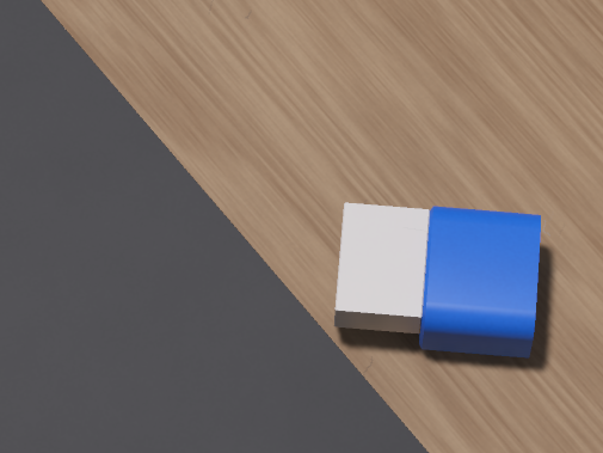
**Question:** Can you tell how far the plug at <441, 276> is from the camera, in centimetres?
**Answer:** Around 63.4 cm.

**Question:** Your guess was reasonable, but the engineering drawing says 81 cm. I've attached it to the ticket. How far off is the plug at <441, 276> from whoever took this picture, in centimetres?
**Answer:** 81 cm.

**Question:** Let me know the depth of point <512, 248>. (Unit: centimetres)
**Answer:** Around 81.3 cm.

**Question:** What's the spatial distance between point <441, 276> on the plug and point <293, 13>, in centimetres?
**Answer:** Around 9.3 cm.

